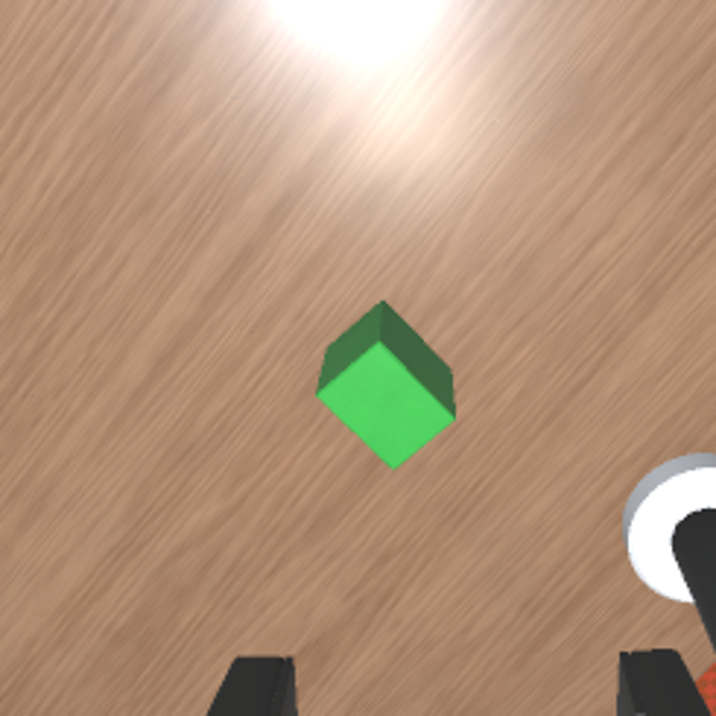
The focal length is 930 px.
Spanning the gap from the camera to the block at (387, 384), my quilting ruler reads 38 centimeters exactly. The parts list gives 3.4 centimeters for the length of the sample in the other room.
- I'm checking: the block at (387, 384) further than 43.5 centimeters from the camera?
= nope
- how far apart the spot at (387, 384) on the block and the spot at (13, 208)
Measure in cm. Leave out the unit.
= 18.1
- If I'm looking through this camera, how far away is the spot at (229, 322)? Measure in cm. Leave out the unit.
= 43.1
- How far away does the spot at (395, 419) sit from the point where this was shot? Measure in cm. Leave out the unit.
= 38.6
